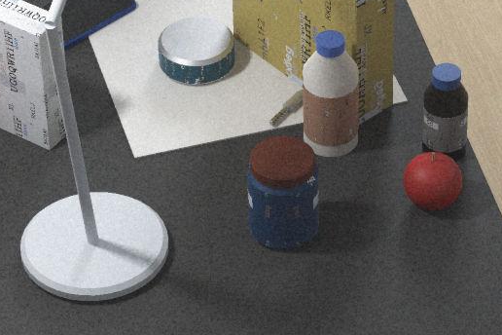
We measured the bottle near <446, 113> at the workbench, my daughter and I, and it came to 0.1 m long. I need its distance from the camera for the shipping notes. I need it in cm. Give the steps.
Real size = 10.0 cm (from the question)
Edge pixels: (444, 153), (446, 63)
Size in the image = √((446 - 444)² + (153 - 63)²) = 90 px
Focal length ≈ 2530 px
Distance from the camera = focal length · real size / size in the image = 2530 · 10.0 / 90 = 281.1 cm
